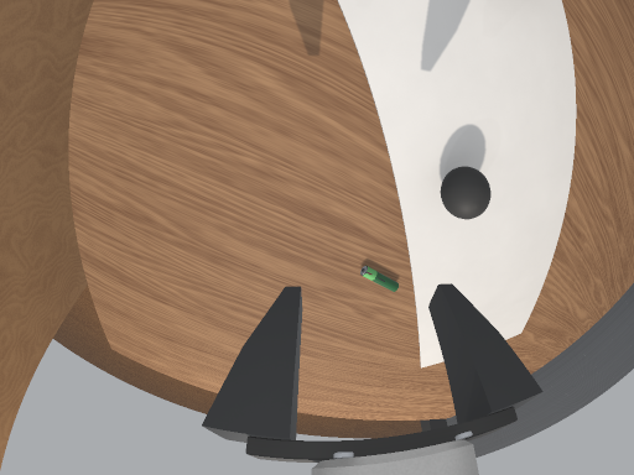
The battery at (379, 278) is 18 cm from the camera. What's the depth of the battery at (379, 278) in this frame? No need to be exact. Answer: 18 cm
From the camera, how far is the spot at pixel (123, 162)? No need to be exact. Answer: 13 cm
